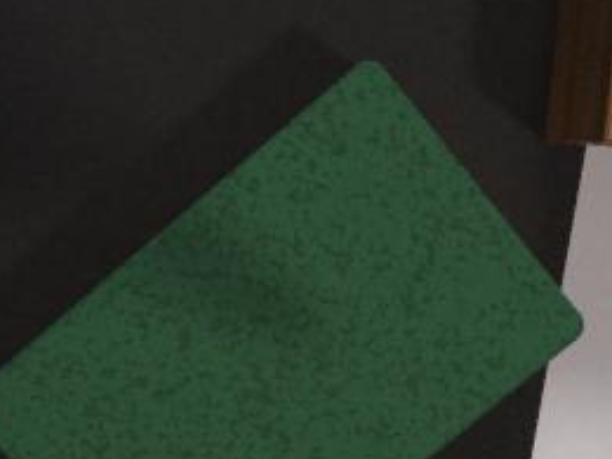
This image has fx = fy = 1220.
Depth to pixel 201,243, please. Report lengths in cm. 24 centimetres
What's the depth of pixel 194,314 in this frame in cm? 24 centimetres
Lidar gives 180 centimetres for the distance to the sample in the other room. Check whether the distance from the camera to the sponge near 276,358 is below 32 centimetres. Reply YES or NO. YES
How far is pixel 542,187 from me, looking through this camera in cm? 28 centimetres
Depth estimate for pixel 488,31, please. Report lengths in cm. 28 centimetres
